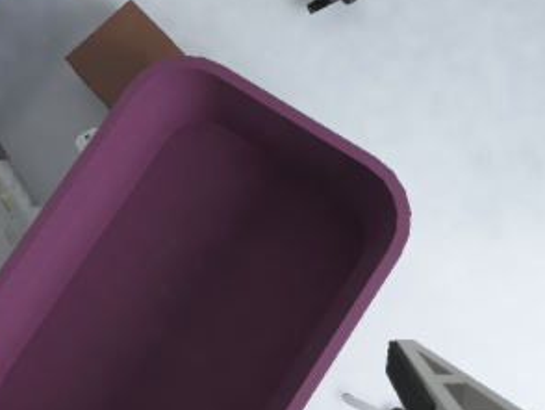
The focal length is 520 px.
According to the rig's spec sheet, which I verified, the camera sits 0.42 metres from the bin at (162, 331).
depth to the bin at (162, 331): 0.42 metres
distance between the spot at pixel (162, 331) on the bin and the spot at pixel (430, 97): 0.3 metres
